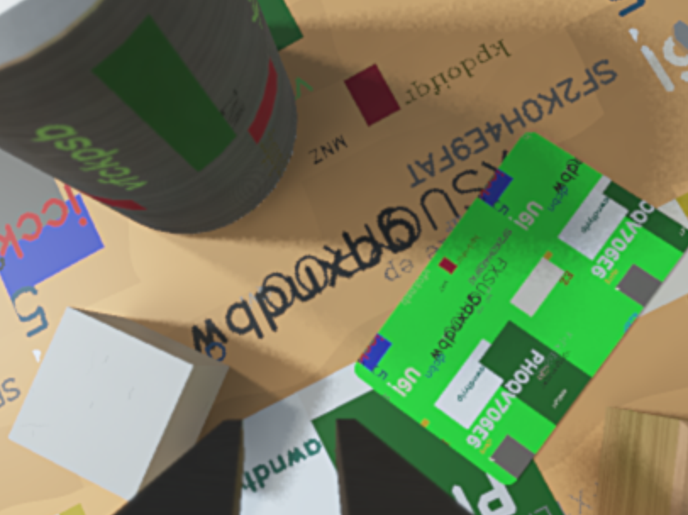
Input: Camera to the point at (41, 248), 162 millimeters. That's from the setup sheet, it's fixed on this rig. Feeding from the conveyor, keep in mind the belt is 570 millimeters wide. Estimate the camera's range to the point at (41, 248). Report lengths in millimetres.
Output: 162 millimeters
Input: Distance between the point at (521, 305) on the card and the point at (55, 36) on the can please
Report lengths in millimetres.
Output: approx. 108 millimeters
